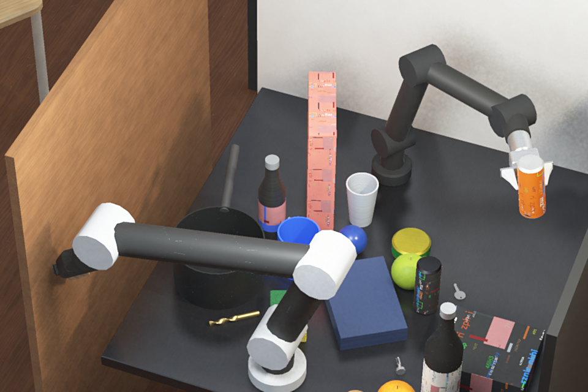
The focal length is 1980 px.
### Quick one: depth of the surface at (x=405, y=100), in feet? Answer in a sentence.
It's roughly 14 ft from the lens.

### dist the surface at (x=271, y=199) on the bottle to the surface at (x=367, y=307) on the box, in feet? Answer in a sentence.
I'd say 1 ft.

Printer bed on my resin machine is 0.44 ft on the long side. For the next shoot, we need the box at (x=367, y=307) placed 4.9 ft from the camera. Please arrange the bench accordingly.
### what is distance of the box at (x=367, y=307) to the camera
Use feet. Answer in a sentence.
I'd estimate 13.7 ft.

